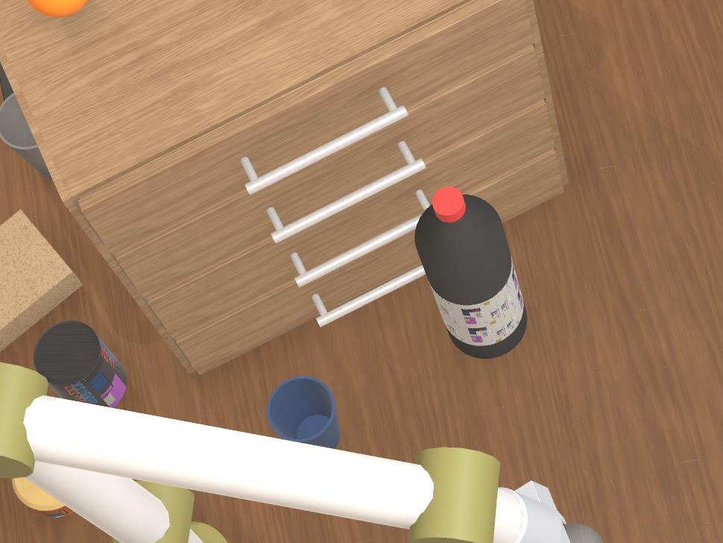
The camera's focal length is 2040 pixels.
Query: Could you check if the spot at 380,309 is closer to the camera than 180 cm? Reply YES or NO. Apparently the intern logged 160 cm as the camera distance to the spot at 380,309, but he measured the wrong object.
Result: NO
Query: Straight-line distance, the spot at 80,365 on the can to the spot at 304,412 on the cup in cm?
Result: 25
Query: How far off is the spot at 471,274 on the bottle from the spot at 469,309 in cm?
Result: 9
